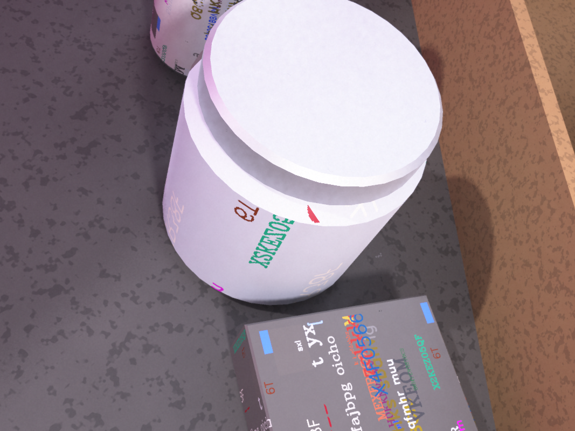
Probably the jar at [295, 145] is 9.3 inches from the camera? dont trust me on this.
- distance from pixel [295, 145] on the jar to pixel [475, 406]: 5.9 inches
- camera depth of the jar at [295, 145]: 7 inches
